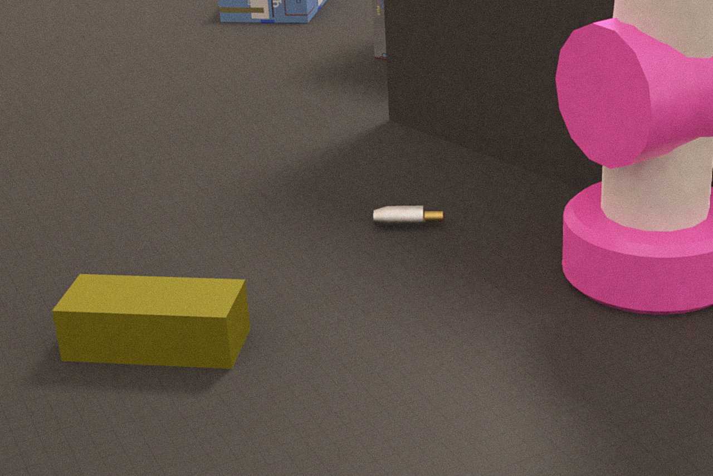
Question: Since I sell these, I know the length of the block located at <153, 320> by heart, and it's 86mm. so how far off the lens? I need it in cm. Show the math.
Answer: Physical size ≈ 8.6 cm (as stated)
Edge pixels: (53, 317), (250, 324)
Size in the image = sqrt((250 - 53)^2 + (324 - 317)^2) = 197 px
Focal length ≈ 1220 px
Distance = focal length * physical size / size in the image = 1220 * 8.6 / 197 = 53.3 cm
